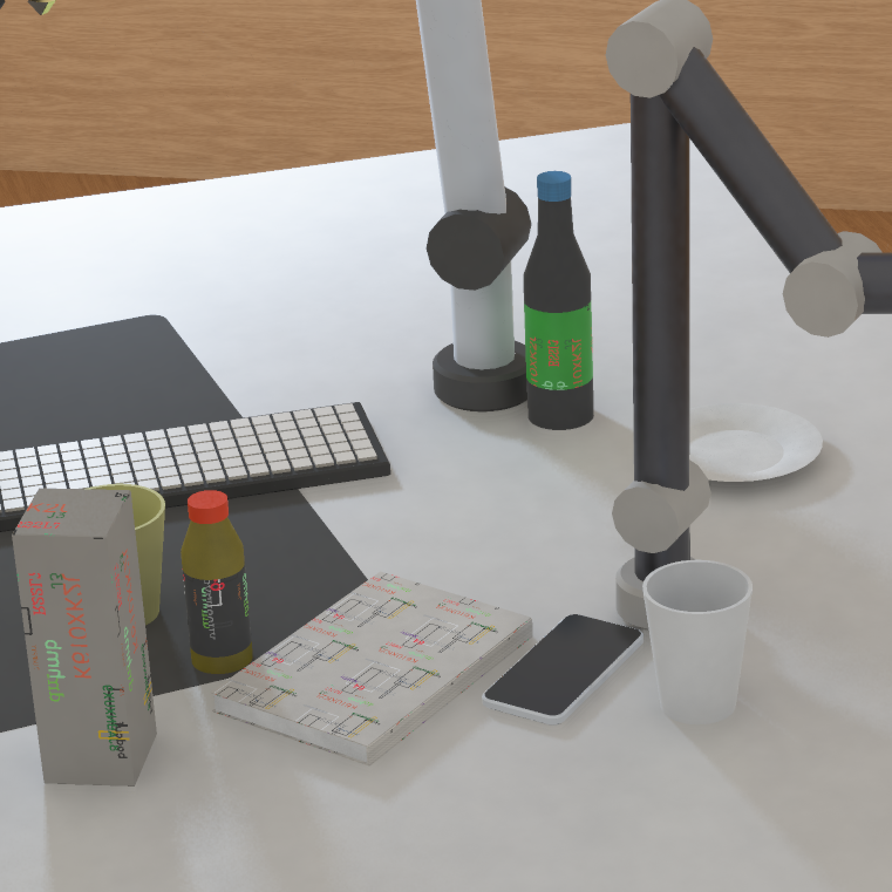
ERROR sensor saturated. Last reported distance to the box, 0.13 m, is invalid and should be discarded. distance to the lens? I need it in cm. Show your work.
True span ≈ 21.6 cm
Edges: (68, 489), (100, 784)
Apparent span = √((100 - 68)² + (784 - 489)²) = 297 px
Focal length ≈ 2810 px
Distance = focal length × true span / apparent span = 2810 × 21.6 / 297 = 204.4 cm
